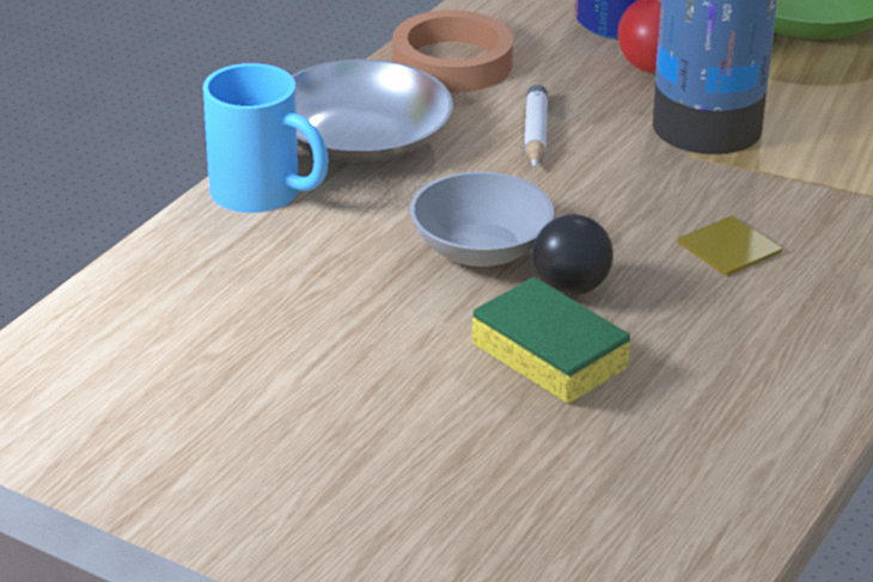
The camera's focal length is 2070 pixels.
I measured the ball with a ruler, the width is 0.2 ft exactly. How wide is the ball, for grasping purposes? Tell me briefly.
No need to estimate: it's 0.2 ft.
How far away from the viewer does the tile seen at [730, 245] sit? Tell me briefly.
That's 5.5 ft.
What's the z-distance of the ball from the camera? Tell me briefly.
It's 5.1 ft away.
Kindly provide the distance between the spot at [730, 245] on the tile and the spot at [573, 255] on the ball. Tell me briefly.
It comes to 0.5 ft.
